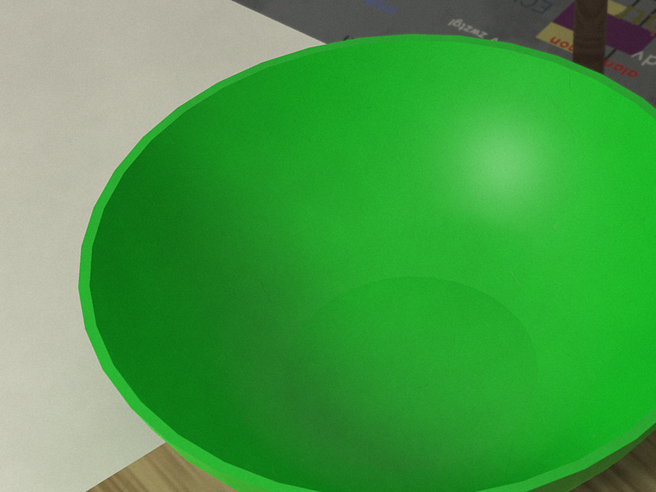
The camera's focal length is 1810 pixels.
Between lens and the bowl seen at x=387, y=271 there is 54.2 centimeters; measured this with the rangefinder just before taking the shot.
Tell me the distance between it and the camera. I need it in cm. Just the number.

54.2

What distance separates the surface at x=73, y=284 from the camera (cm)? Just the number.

55.5

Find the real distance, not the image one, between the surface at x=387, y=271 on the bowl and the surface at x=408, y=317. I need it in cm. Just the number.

2

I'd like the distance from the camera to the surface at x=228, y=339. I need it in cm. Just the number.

51.9

